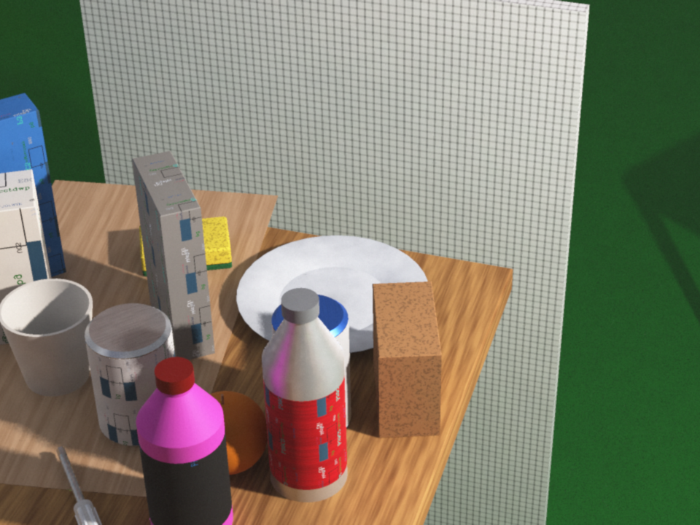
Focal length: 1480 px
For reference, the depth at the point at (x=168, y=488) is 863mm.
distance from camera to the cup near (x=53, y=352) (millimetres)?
~977mm.
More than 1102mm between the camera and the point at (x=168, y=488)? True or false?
False.
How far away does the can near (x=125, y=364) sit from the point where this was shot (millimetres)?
~921mm.
